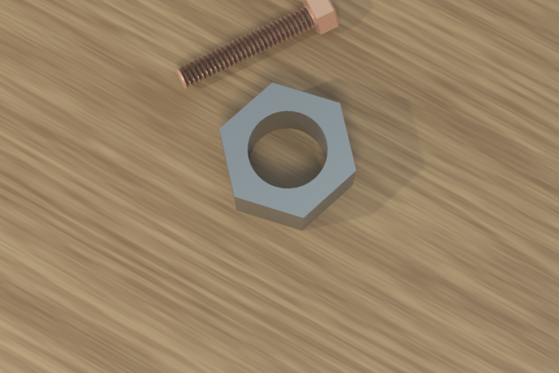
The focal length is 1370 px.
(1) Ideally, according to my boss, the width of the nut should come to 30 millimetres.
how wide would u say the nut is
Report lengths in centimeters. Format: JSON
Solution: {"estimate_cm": 3.9}
